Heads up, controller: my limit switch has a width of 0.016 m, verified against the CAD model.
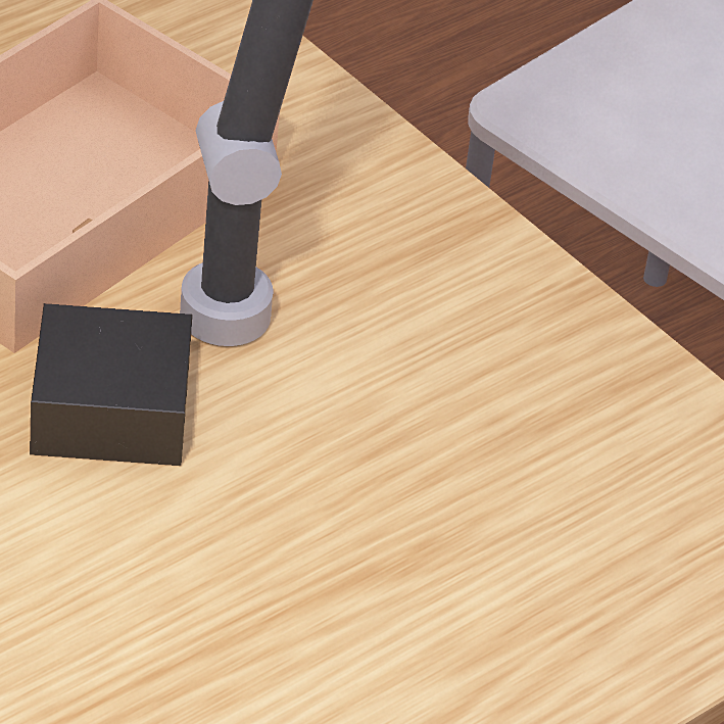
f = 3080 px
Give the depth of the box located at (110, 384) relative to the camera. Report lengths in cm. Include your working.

Actual size: about 11.1 cm
Edges: (33, 378), (186, 390)
Apparent size = sqrt((186 - 33)^2 + (390 - 378)^2) = 153 px
Distance = focal length * actual size / apparent size = 3080 * 11.1 / 153 = 223.5 cm
